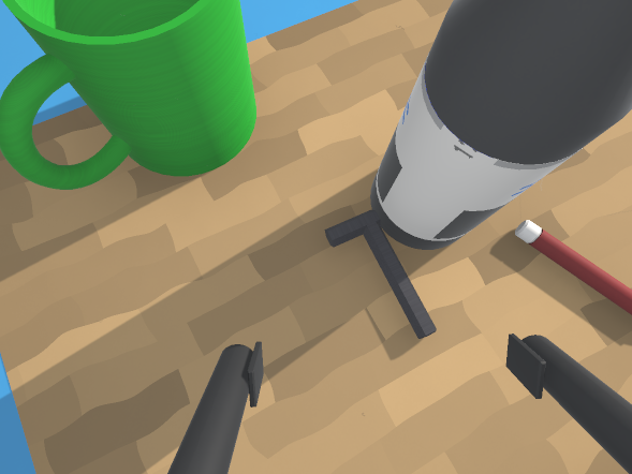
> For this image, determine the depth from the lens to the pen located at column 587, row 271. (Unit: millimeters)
179 mm
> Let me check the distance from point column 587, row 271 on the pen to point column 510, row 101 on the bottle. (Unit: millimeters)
129 mm
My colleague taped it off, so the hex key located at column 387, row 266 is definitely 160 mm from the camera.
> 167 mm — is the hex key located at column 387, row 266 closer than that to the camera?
yes
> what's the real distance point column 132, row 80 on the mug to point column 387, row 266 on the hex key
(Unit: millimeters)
114 mm
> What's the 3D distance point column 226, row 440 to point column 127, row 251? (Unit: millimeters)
126 mm
